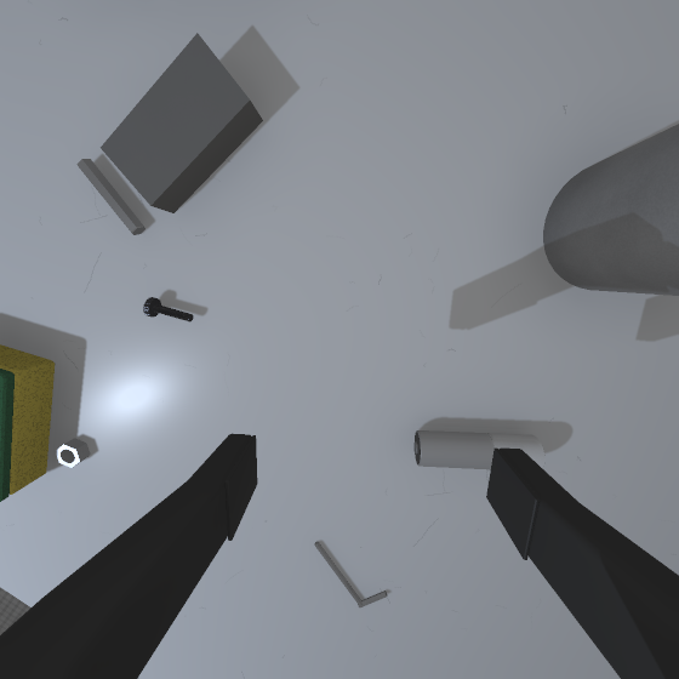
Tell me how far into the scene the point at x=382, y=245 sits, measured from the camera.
~17.2 cm
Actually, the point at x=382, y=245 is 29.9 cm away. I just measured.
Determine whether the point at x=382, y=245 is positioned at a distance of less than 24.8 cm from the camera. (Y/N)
N
